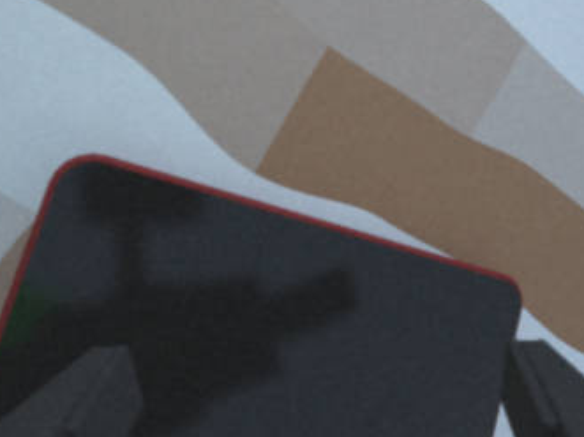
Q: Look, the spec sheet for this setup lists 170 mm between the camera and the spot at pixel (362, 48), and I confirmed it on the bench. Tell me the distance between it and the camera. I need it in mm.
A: 170 mm
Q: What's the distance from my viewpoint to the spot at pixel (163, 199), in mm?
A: 146 mm
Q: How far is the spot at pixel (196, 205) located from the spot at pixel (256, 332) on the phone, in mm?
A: 44 mm
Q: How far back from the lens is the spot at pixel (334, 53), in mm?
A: 167 mm
